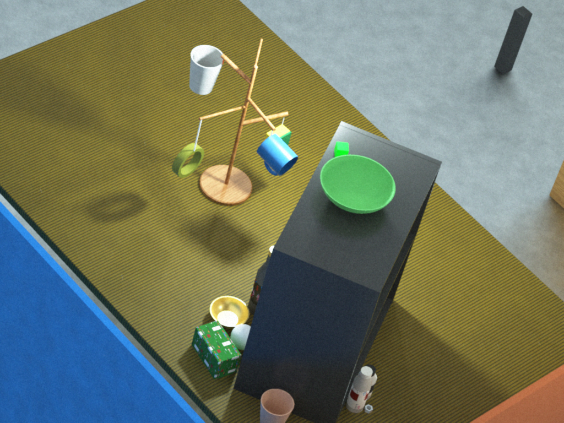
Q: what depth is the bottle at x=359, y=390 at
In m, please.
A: The distance between the lens and the bottle at x=359, y=390 is 5.29 metres.
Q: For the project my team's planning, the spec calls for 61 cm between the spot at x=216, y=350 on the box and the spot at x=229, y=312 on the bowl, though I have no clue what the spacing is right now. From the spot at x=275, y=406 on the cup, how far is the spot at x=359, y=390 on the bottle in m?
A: Going straight from the spot at x=275, y=406 on the cup to the spot at x=359, y=390 on the bottle covers 0.22 metres.
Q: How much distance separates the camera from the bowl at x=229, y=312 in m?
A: The distance from the camera to the bowl at x=229, y=312 is 5.5 metres.
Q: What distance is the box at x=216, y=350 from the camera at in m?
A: The box at x=216, y=350 has a depth from the camera of 5.31 metres.
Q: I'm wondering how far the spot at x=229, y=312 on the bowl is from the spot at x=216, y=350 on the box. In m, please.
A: Measured in 3D, the distance from the spot at x=216, y=350 on the box to the spot at x=229, y=312 on the bowl is 0.21 metres.
